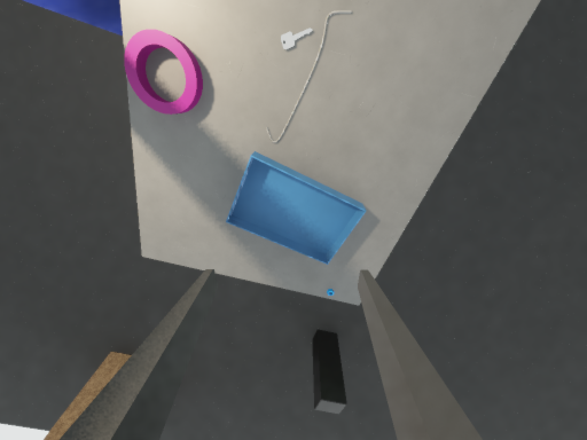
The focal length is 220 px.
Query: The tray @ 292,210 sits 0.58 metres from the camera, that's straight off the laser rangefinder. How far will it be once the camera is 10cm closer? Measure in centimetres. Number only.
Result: 48
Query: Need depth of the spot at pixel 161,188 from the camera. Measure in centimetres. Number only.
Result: 57.1
